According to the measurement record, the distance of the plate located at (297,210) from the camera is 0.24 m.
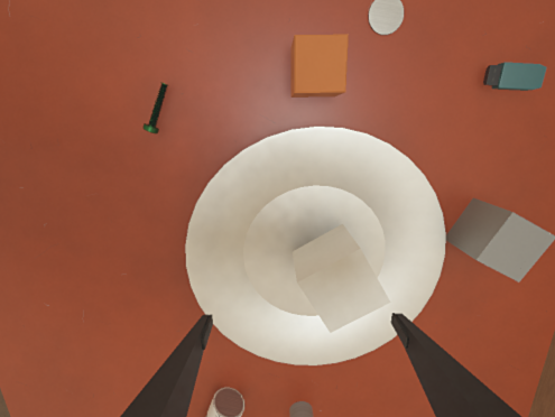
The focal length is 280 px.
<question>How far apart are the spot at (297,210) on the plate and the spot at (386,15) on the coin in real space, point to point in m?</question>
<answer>0.157 m</answer>
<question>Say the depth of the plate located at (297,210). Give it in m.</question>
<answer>0.24 m</answer>
